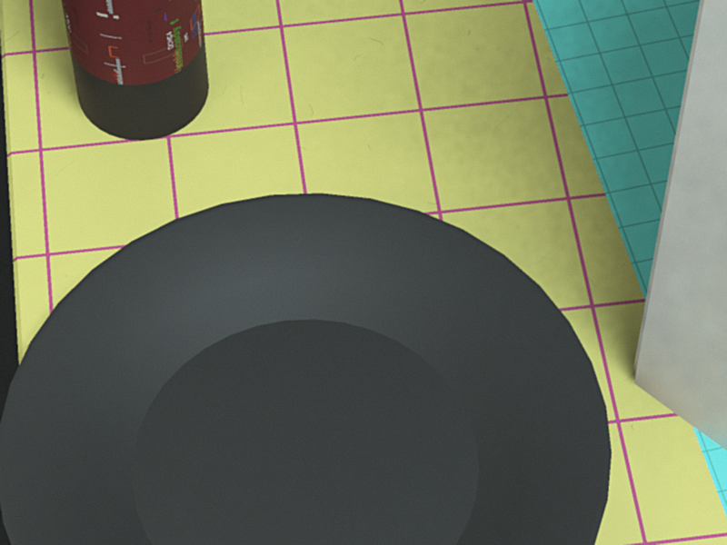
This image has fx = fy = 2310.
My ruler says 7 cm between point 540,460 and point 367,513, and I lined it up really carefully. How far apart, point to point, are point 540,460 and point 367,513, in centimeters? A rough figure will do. 7
